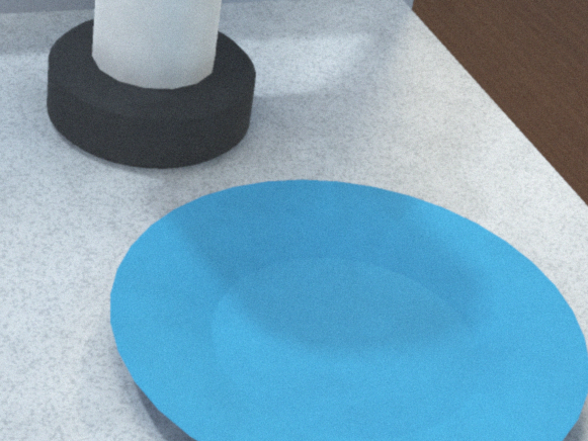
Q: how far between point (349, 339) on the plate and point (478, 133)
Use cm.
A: Approximately 20.4 cm.
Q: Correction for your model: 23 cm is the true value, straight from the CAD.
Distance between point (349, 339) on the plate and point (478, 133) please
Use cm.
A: 23 cm.
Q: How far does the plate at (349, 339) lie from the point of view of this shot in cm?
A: Approximately 62.9 cm.
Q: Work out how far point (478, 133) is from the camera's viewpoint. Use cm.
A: Approximately 81.1 cm.
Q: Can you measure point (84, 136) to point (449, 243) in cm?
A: Approximately 20.8 cm.
